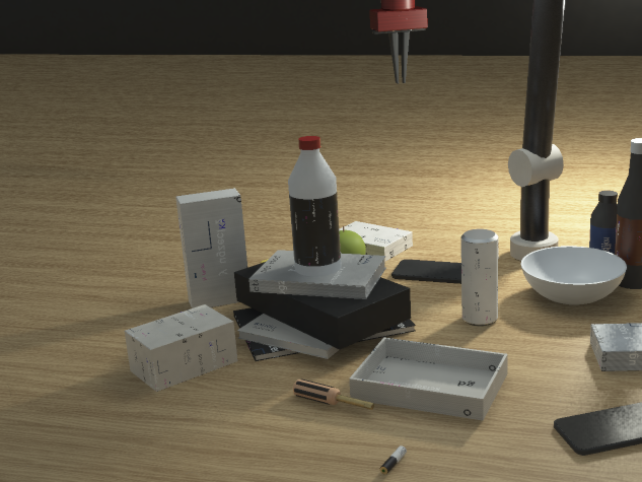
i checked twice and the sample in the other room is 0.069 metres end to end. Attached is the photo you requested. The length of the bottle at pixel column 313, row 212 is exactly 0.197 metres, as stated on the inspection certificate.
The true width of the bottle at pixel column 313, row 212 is 0.064 metres.
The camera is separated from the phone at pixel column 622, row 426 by 1.048 metres.
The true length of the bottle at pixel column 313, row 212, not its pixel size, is 0.197 metres.
